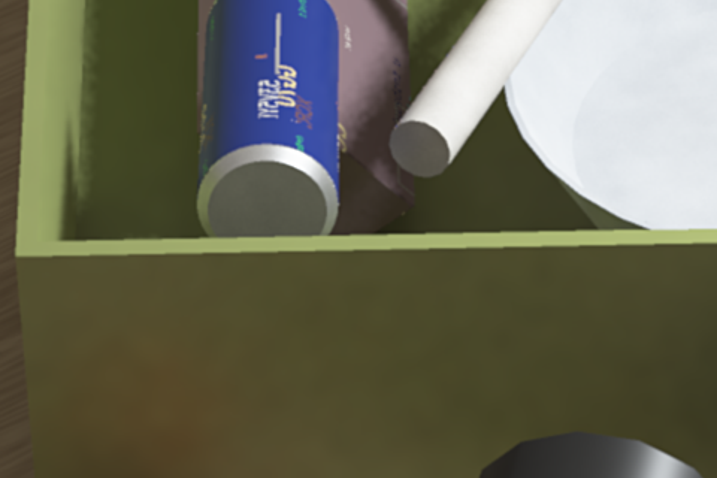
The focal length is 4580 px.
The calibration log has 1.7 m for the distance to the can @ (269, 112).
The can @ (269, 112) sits 1.7 m from the camera.
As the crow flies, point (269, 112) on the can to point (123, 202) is 0.21 m.
